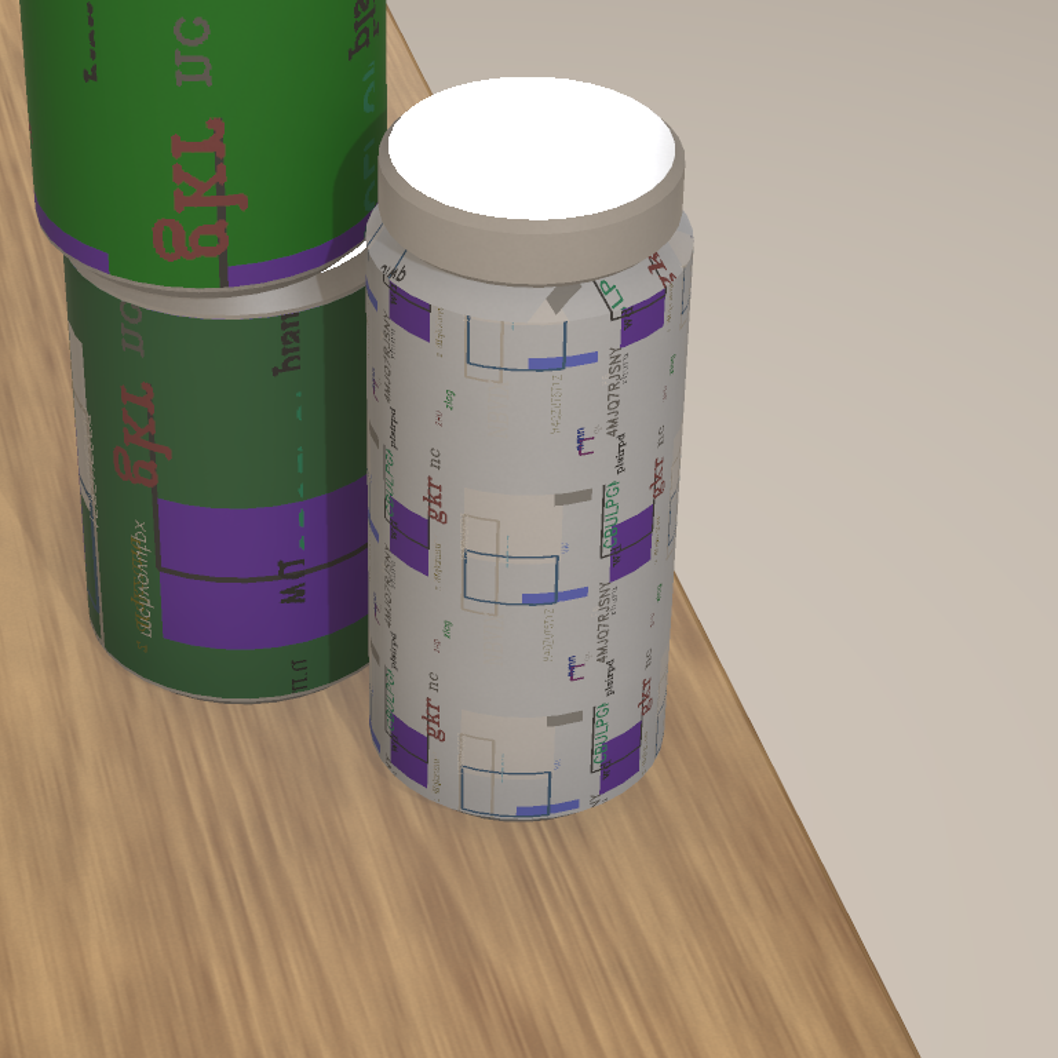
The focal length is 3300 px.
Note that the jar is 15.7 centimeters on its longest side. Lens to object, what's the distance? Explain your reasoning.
Physical size = 15.7 cm, as given
Edge pixels: (529, 77), (529, 820)
Size in pixels = 820 - 77 = 743 px
Depth = focal length * physical size / size in pixels = 3300 * 15.7 / 743 = 69.7 cm
